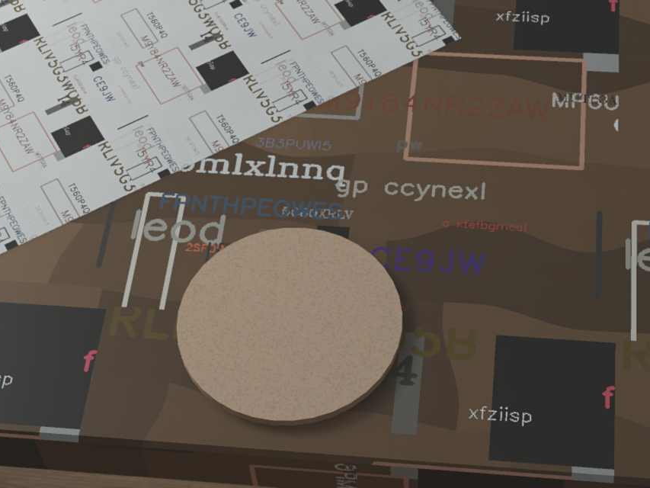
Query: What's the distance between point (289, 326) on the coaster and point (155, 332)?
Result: About 5 centimeters.
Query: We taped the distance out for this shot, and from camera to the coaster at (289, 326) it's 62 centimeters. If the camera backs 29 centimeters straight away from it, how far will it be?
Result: 91 centimeters.
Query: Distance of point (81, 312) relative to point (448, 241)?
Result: About 15 centimeters.
